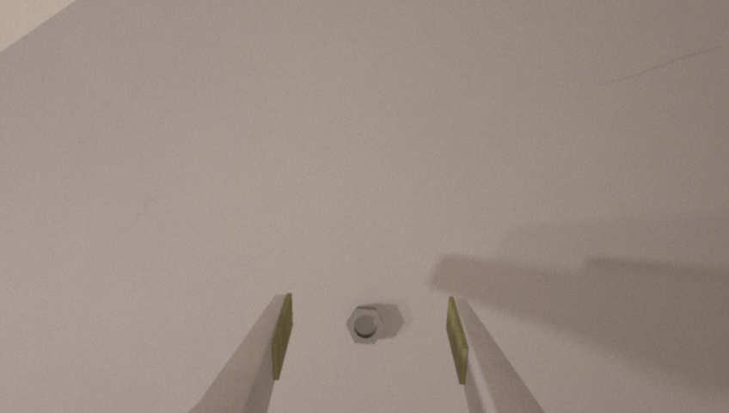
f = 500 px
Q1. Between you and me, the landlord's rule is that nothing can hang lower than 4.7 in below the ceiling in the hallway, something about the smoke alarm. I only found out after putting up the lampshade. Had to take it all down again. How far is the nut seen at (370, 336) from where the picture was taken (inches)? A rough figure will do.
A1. 7 in

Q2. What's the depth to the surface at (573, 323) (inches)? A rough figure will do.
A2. 8 in

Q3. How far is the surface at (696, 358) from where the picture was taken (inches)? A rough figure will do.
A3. 8 in

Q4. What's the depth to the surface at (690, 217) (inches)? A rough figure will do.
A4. 8 in

